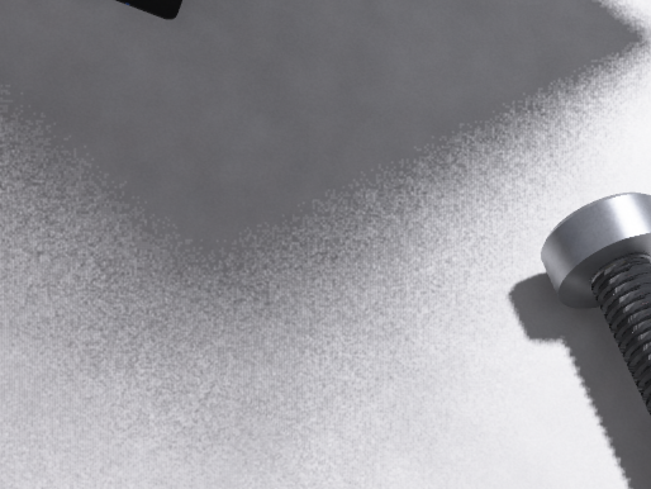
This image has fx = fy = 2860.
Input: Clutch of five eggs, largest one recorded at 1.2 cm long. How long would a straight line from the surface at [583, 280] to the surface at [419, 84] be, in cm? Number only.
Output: 8.6
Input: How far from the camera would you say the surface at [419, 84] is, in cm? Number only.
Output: 84.3
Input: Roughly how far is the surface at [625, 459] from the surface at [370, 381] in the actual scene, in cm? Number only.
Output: 7.5
